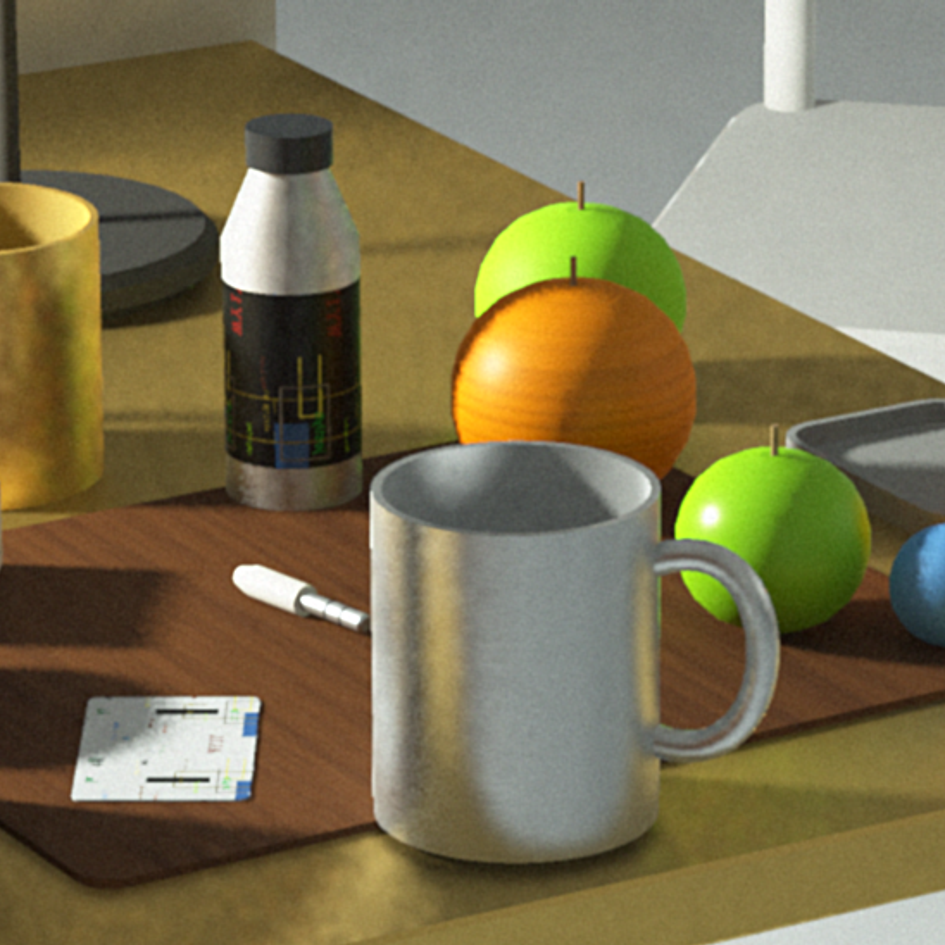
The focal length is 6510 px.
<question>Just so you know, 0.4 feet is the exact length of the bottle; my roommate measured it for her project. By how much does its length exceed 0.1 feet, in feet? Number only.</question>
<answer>0.3</answer>
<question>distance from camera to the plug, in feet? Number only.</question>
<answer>6.3</answer>
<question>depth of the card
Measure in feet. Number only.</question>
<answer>6</answer>
